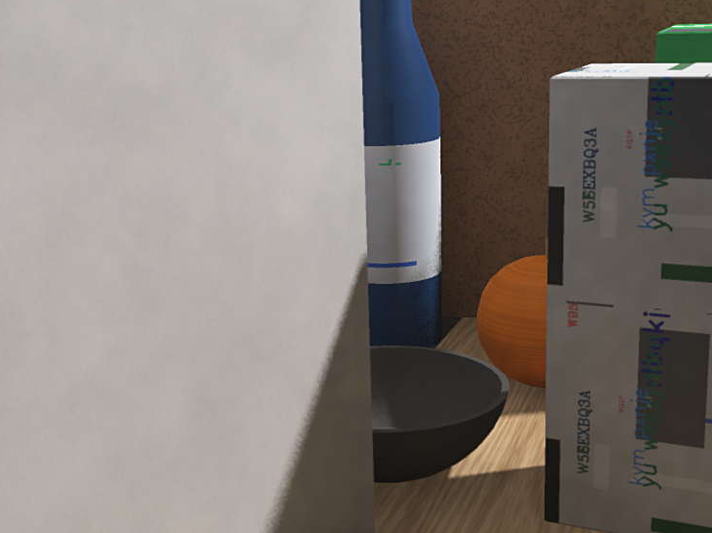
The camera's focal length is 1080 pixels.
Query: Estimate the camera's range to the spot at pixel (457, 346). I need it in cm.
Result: around 60.5 centimeters
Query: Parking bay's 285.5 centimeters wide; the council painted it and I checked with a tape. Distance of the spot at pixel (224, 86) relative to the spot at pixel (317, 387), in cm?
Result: around 10.6 centimeters
